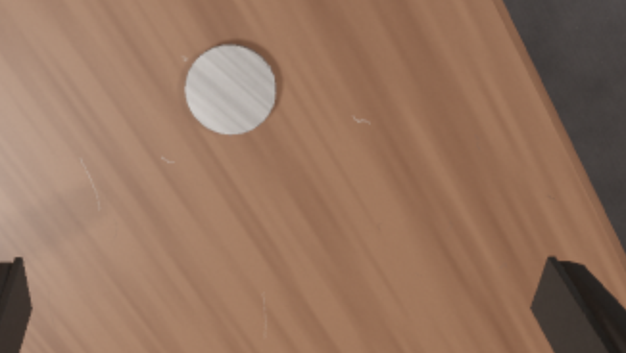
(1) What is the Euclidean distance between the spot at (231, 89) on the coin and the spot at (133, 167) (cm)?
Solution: 3.3
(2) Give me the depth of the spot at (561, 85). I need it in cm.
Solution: 93.2
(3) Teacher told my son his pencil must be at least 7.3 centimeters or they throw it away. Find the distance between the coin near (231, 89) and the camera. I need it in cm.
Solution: 17
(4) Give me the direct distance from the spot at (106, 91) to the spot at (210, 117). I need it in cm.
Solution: 2.6
